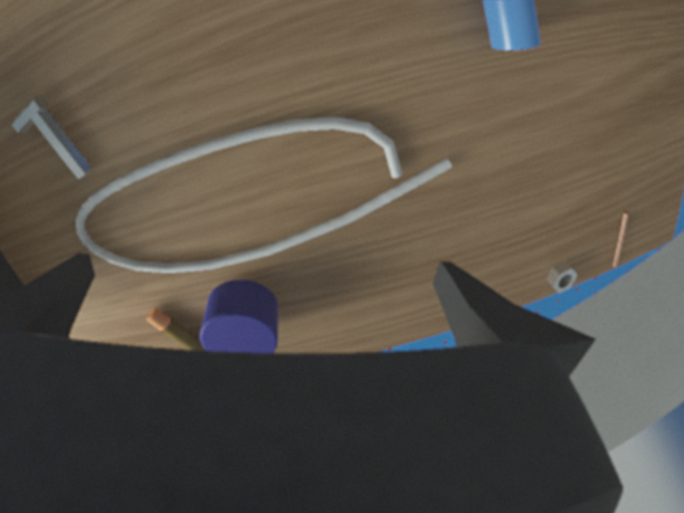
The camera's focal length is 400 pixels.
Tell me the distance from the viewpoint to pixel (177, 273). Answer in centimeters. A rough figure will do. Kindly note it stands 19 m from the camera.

19 m can't be right. It looks like about 19 centimeters.

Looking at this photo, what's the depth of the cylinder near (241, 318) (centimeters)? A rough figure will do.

about 17 centimeters

